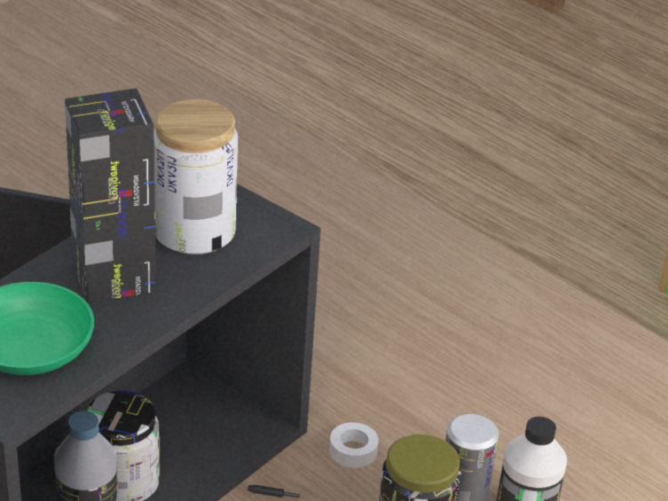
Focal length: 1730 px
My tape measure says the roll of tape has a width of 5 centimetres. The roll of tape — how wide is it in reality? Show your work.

True span = 5.0 cm (given)
No estimate is needed, so the answer is 5.0 cm.
